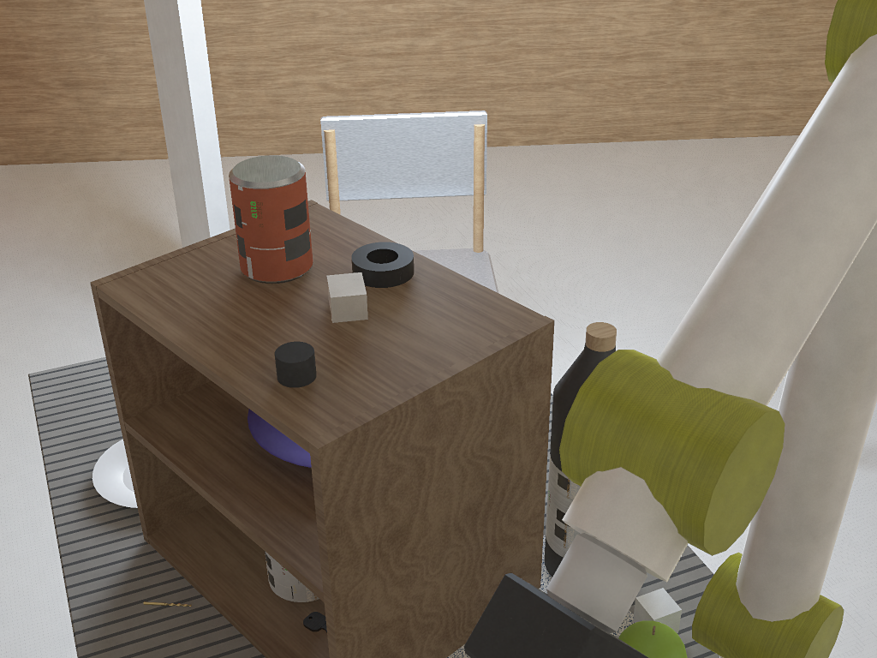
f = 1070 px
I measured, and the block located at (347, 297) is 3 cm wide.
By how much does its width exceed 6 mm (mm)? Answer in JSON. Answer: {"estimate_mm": 24}
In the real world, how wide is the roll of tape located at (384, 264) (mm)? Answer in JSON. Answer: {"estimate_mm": 53}
